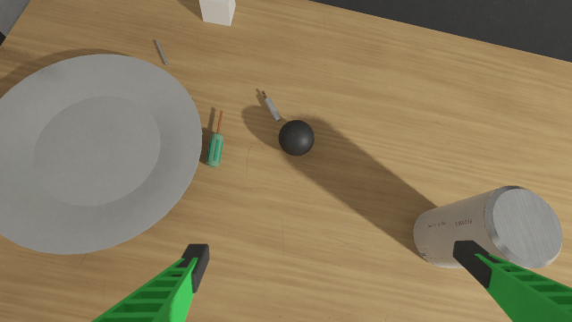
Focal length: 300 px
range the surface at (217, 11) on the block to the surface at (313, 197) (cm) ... 27.9
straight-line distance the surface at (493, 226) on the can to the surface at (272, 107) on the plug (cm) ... 25.8
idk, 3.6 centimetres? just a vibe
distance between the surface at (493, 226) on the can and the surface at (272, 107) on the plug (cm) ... 25.8
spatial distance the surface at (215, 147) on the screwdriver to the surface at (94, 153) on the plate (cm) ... 13.8
